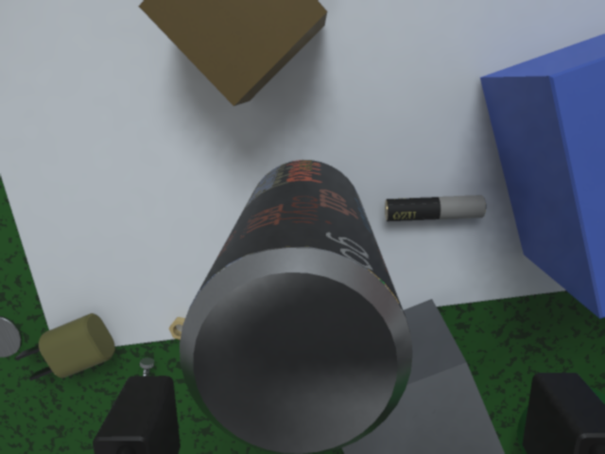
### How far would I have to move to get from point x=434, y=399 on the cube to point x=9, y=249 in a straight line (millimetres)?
210 millimeters

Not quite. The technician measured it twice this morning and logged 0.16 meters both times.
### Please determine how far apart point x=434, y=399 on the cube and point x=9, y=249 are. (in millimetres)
160 millimeters

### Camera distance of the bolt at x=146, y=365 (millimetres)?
196 millimeters

